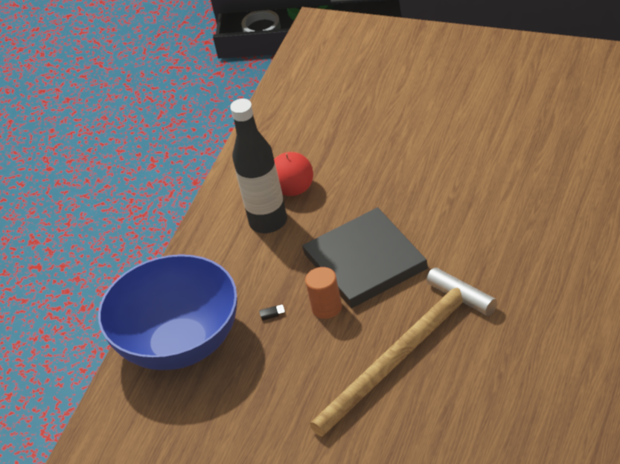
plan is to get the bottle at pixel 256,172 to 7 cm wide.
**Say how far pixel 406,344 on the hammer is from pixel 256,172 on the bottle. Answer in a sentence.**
As the crow flies, pixel 406,344 on the hammer to pixel 256,172 on the bottle is 36 cm.

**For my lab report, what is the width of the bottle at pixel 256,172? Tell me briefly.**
Width-wise, the bottle at pixel 256,172 comes in at 6 cm.

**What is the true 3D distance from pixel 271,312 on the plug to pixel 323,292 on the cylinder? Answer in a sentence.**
A string stretched from pixel 271,312 on the plug to pixel 323,292 on the cylinder would measure 10 cm.

